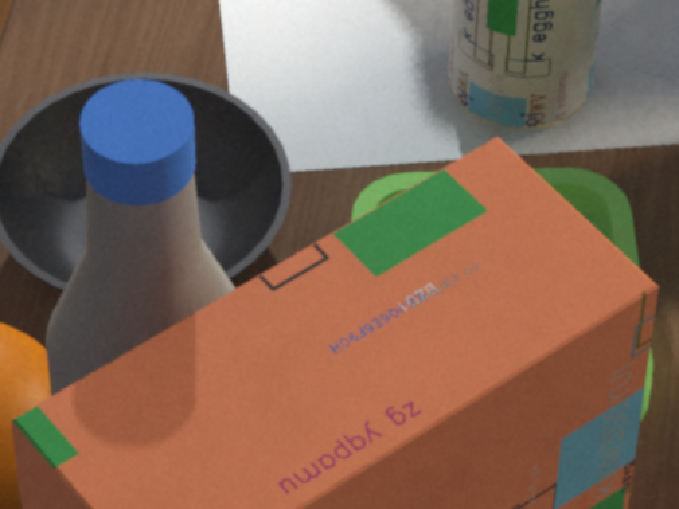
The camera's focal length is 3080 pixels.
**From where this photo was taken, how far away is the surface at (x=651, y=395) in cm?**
104.4

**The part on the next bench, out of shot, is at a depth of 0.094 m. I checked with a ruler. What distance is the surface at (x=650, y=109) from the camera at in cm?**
112.7

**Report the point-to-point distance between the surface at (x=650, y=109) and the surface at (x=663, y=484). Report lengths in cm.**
16.7

